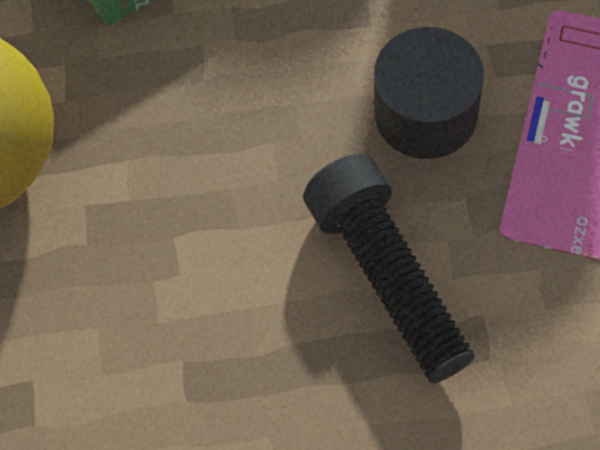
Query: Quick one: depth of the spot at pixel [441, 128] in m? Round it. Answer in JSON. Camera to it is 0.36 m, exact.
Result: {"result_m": 0.36}
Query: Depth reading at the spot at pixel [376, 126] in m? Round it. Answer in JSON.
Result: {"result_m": 0.38}
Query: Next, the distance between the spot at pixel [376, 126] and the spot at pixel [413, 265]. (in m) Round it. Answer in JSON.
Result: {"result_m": 0.06}
